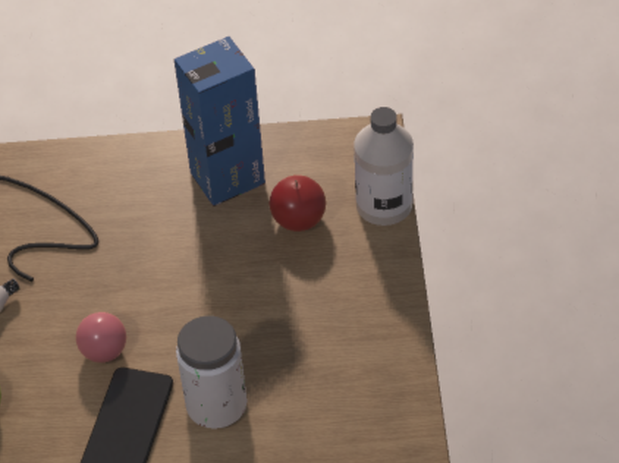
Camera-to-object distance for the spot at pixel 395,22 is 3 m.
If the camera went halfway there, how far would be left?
That would be 1.5 m.
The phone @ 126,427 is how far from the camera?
It's 1.71 m away.
